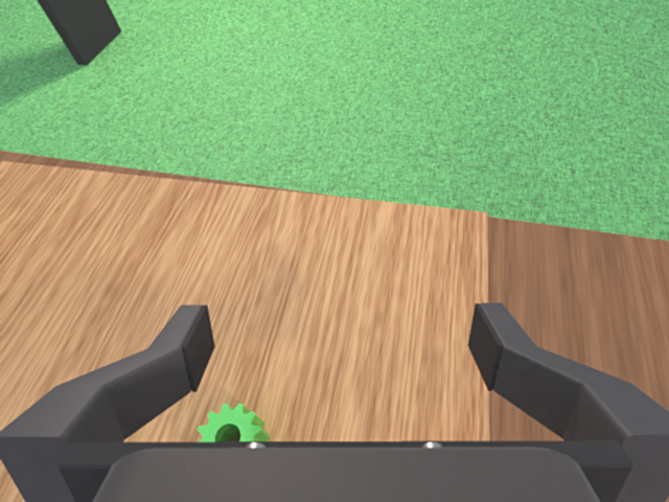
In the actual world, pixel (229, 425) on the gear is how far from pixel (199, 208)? 15 centimetres
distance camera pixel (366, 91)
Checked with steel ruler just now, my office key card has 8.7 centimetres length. 143.3 centimetres
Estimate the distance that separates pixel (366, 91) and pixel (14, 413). 142.3 centimetres
